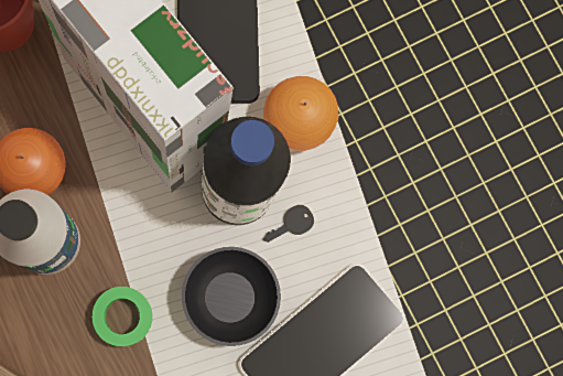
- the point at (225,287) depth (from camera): 32.4 inches
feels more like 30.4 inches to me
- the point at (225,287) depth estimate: 32.4 inches
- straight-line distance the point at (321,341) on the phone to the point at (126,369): 6.9 inches
